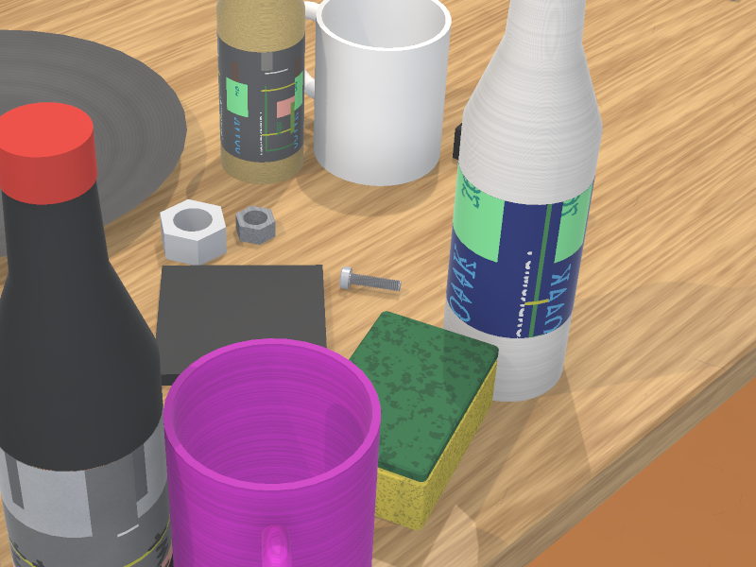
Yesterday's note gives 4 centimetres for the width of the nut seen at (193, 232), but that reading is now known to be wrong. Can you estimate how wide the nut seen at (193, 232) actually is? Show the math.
Depth ~ 75.2 cm
Edges: (162, 234), (225, 230)
Span in pixels = sqrt((225 - 162)**2 + (234 - 230)**2) = 63 px
Focal length ~ 1450 px
Actual span = depth * span in pixels / focal length = 75.2 * 63 / 1450 = 3.3 cm
